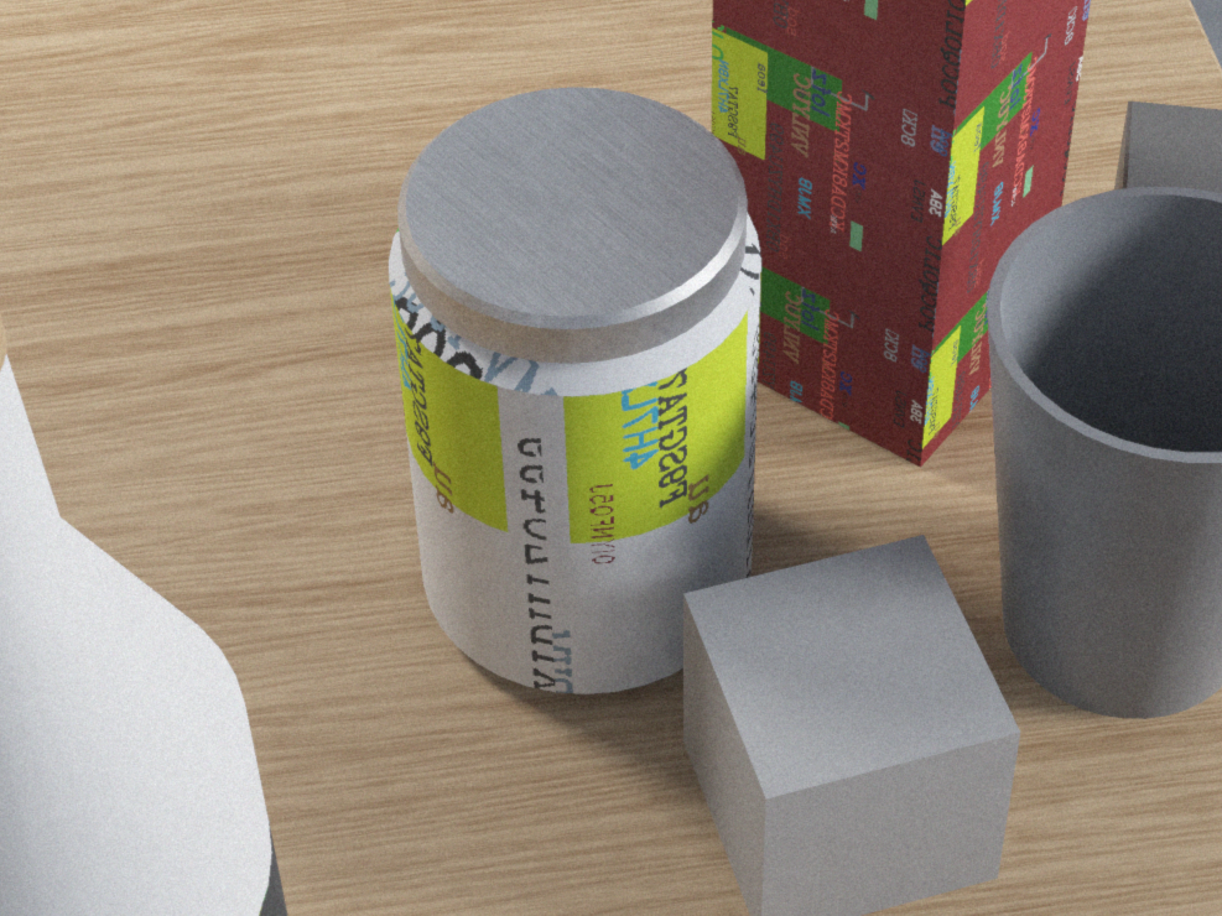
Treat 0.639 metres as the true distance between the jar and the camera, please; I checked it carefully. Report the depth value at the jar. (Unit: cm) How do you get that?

Distance from the camera ≈ 63.9 cm (given)
Answer: 63.9 cm
